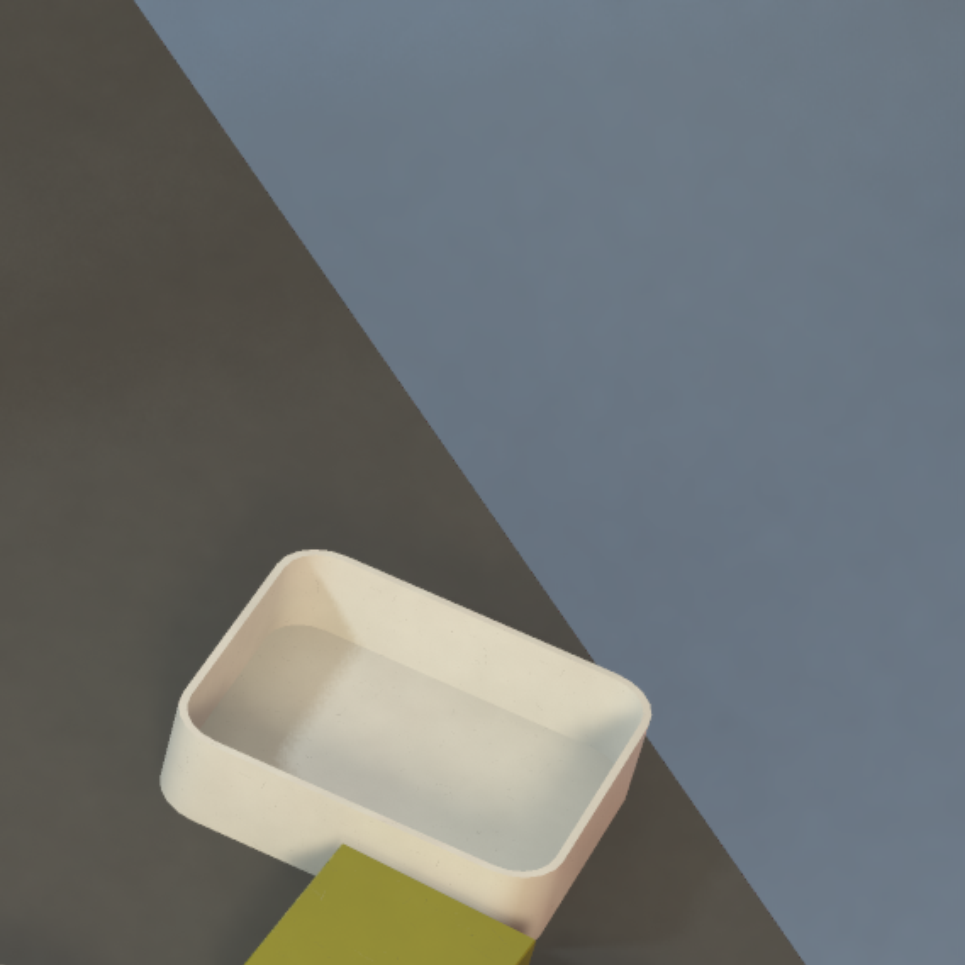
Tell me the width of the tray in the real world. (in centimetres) ~21 centimetres
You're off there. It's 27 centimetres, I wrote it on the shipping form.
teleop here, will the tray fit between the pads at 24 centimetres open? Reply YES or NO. NO
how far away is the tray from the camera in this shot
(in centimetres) ~385 centimetres
